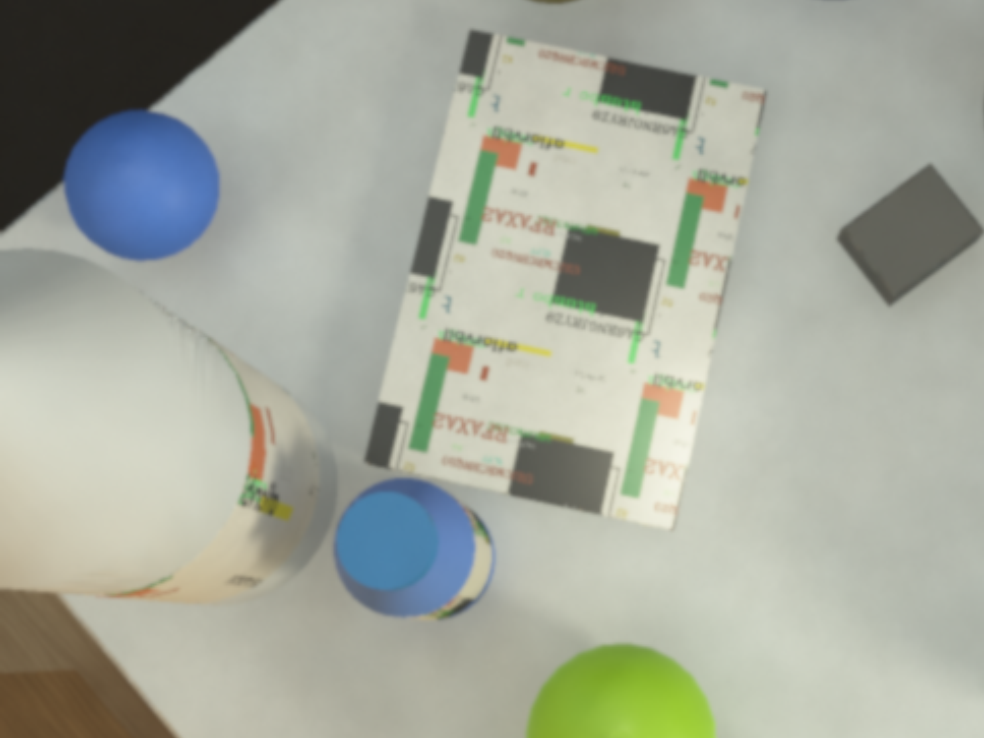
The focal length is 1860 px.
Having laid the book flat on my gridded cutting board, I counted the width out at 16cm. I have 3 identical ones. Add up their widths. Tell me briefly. That would be 48cm.
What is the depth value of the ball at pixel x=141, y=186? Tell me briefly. 90.7cm from the camera.
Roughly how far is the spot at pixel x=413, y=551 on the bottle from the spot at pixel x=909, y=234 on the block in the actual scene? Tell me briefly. I get 31.9cm.
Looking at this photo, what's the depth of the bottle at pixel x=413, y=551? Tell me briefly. The camera is 77.2cm from the bottle at pixel x=413, y=551.
